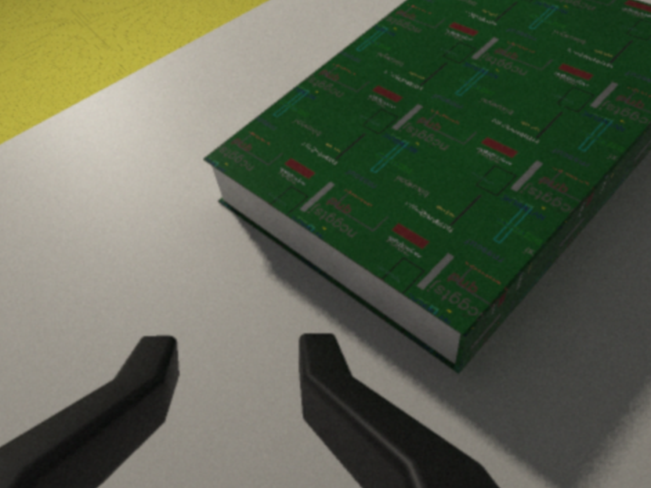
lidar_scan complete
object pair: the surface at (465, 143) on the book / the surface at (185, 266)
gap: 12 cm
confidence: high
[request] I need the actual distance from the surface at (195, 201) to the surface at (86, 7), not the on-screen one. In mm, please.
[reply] 1638 mm
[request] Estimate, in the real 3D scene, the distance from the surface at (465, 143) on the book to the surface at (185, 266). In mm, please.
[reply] 120 mm
